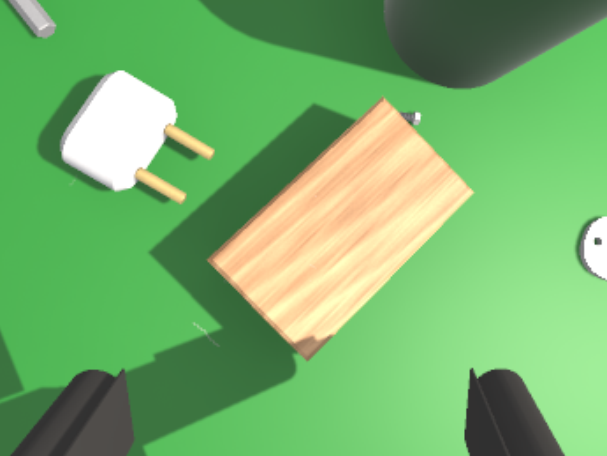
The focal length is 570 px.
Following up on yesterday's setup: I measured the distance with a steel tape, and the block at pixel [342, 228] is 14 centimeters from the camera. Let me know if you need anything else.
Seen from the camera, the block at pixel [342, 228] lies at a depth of 14 centimeters.
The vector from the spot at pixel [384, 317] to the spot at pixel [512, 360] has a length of 4.1 centimeters.
